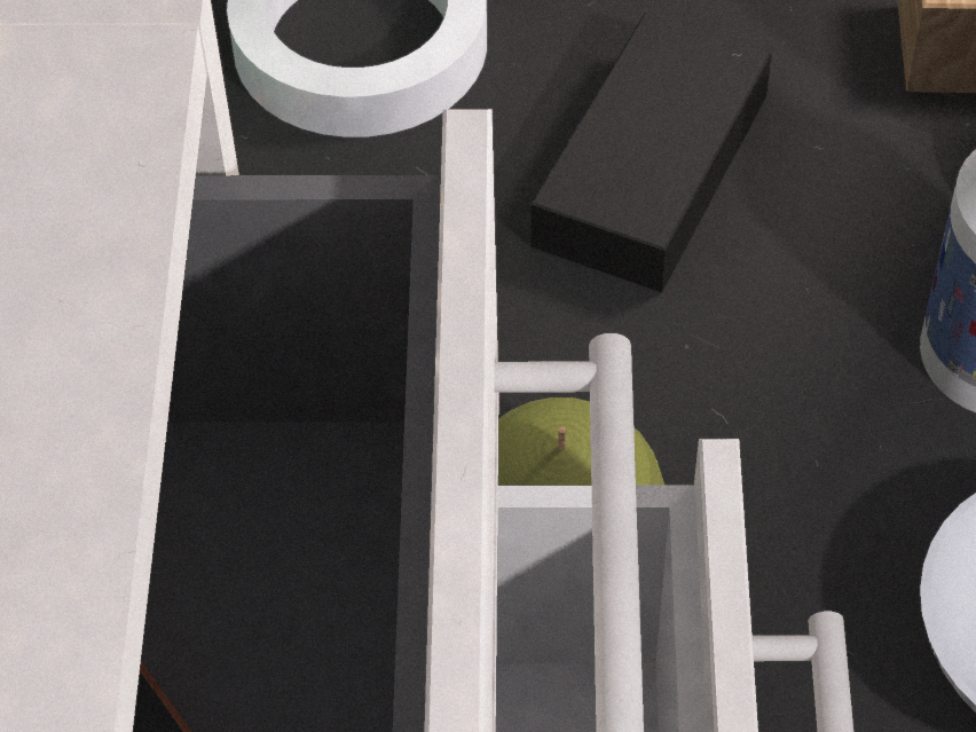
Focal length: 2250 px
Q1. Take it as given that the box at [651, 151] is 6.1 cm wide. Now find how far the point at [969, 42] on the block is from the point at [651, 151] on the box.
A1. About 14.3 cm.

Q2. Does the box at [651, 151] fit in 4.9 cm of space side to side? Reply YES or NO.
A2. NO.

